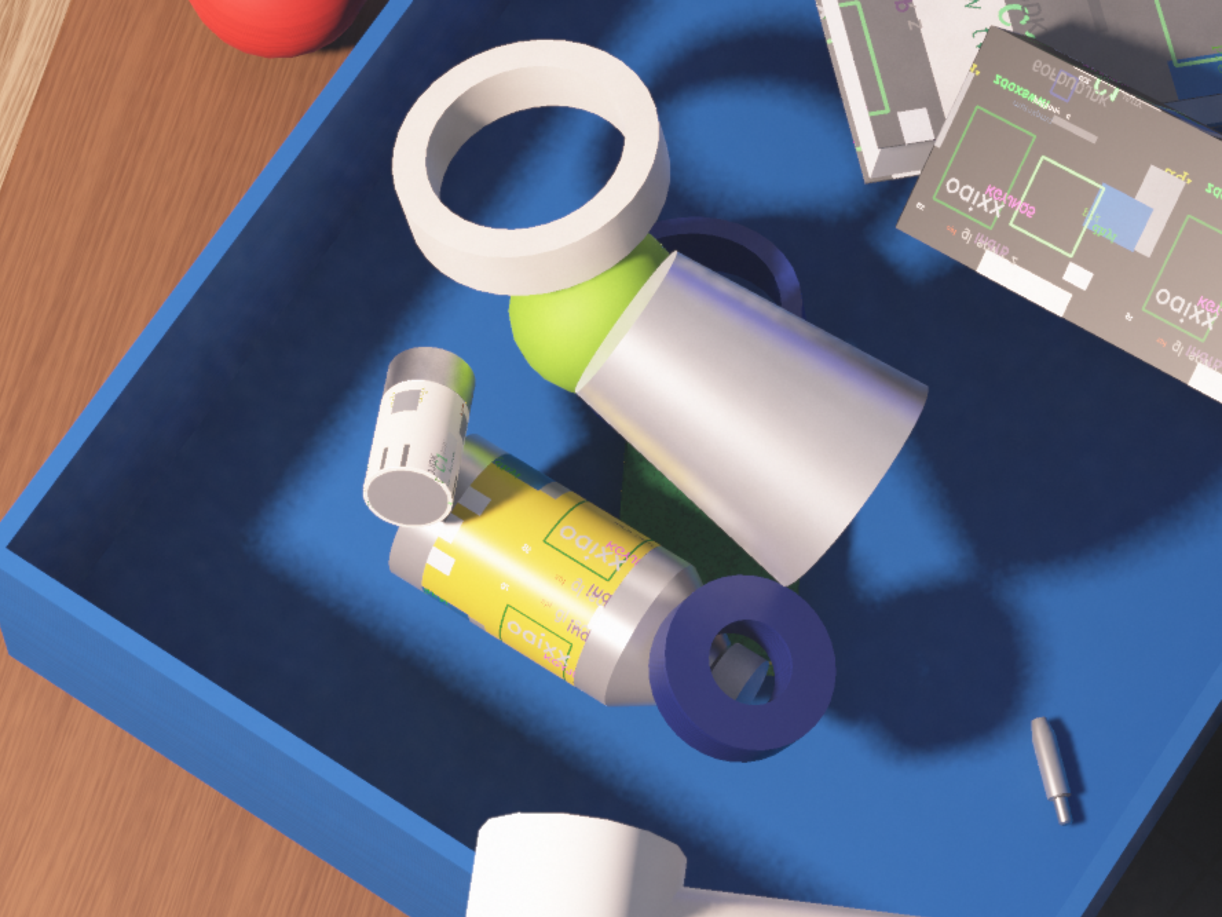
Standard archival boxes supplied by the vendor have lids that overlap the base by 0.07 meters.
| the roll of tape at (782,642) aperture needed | 0.07 meters |
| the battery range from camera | 1.73 meters |
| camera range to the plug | 1.8 meters |
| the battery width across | 0.03 meters |
